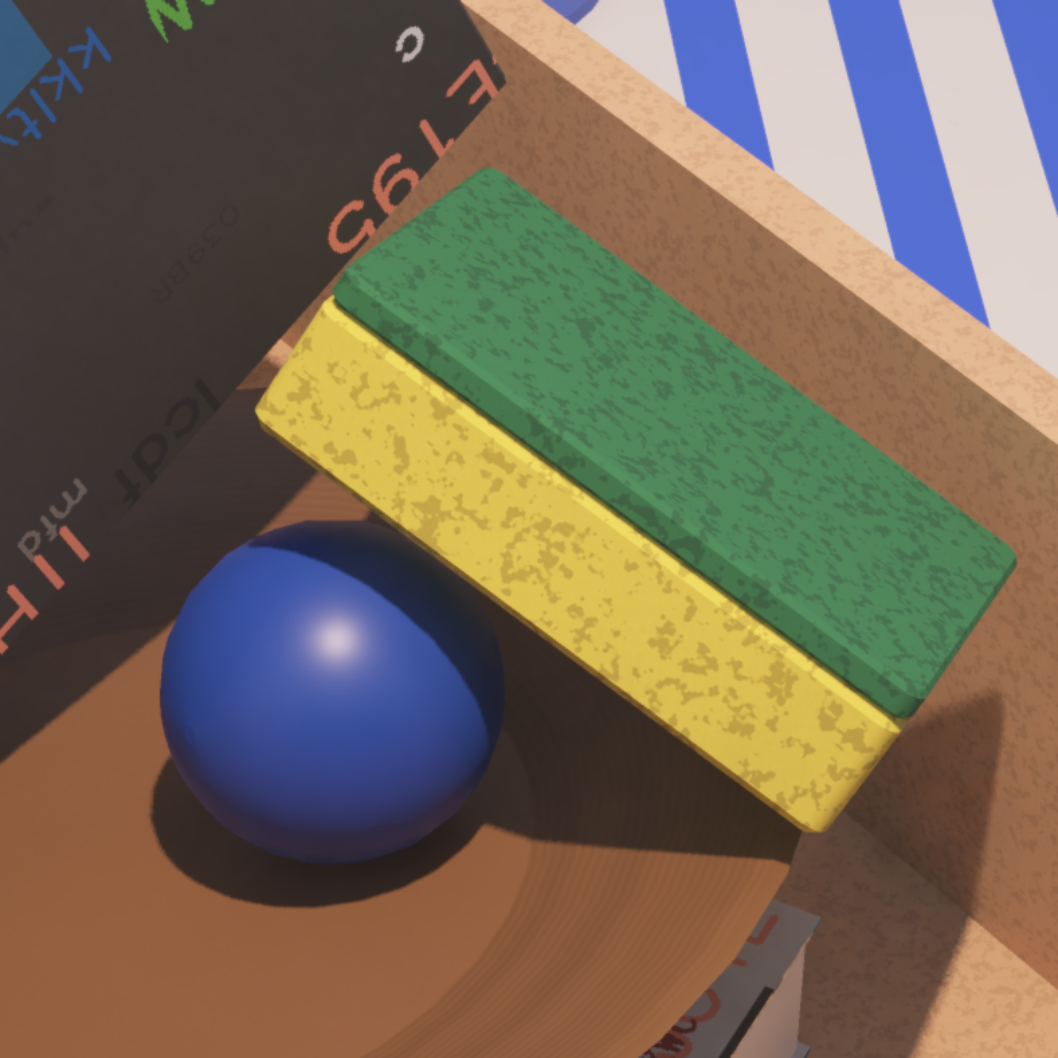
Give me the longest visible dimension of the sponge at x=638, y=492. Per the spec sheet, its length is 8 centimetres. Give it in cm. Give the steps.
Actual size ≈ 8.0 cm (as stated)
Answer: 8.0 cm
